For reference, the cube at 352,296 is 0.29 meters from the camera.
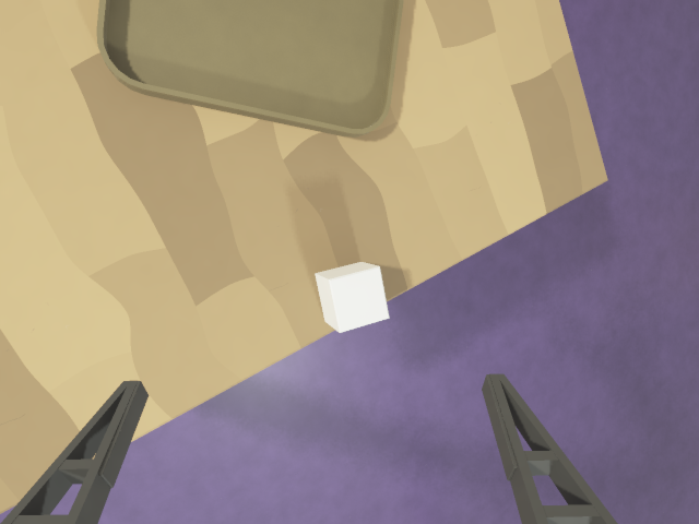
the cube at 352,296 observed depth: 0.29 meters
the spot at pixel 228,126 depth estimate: 0.29 meters
